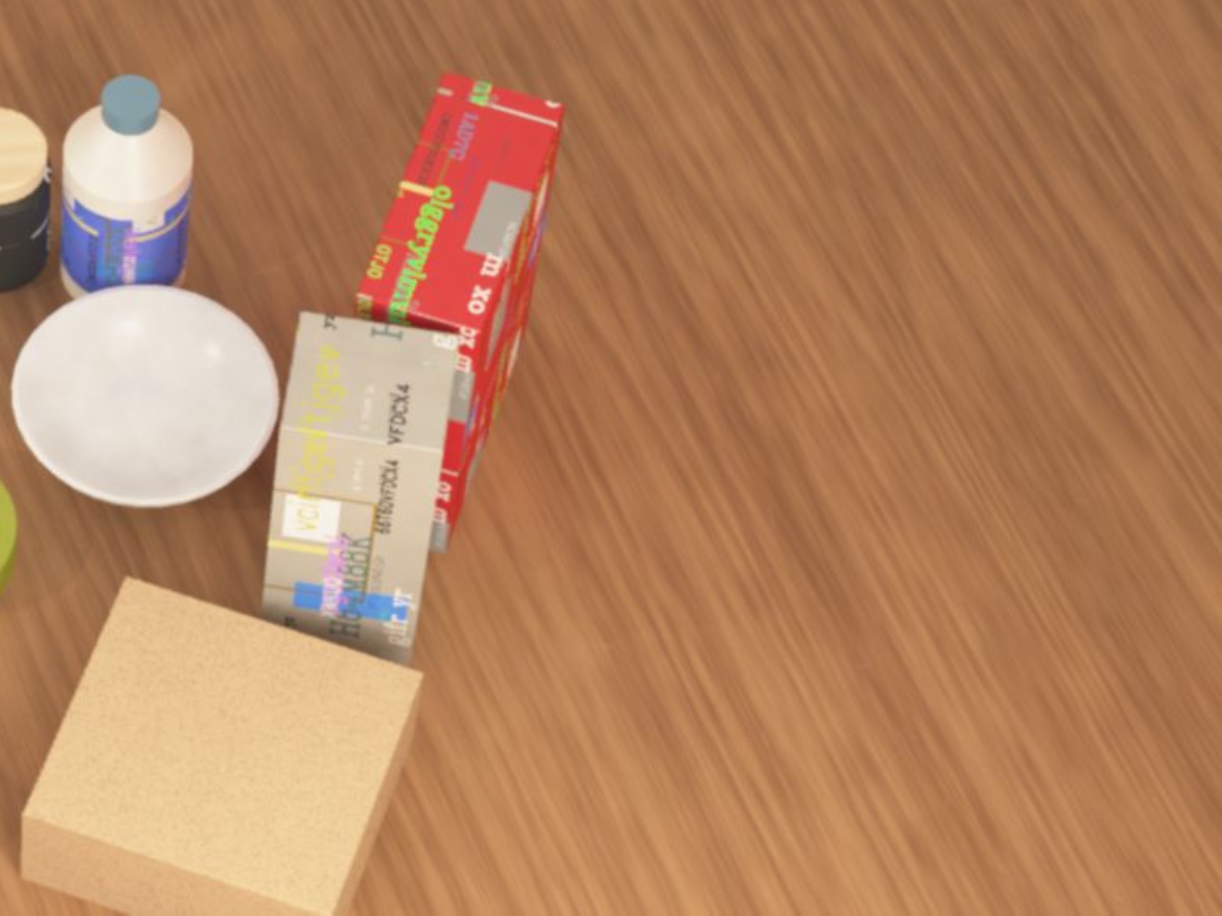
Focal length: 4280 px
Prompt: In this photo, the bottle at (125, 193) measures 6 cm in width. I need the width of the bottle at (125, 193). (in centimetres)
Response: 6 cm.

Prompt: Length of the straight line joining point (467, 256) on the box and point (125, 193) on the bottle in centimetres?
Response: Approximately 20 cm.

